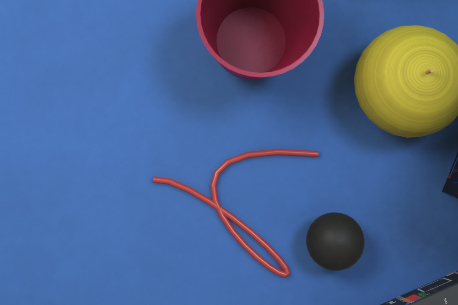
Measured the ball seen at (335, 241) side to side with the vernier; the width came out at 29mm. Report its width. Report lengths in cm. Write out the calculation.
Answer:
True size: about 2.9 cm, as given
Answer: 2.9 cm
